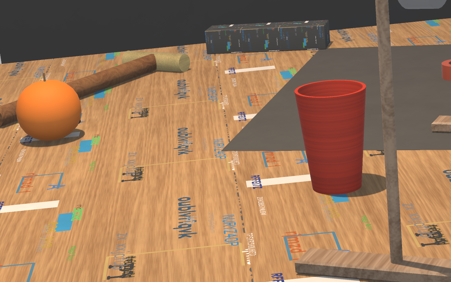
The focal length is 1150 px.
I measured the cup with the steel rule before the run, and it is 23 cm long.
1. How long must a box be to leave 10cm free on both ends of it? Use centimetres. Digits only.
43
